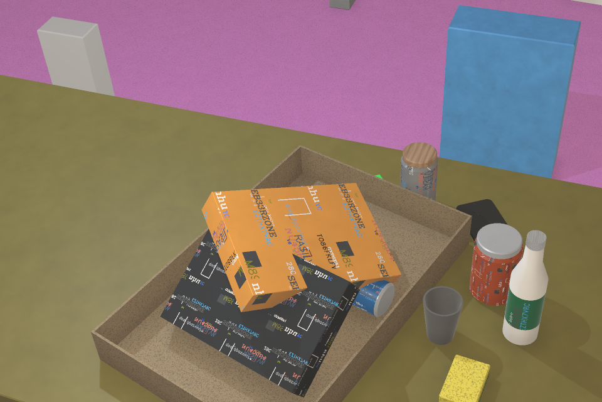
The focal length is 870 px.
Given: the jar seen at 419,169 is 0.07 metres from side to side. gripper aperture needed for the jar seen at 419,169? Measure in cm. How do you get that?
Real size = 7.0 cm, as given
No estimate is needed, so the answer is 7.0 cm.
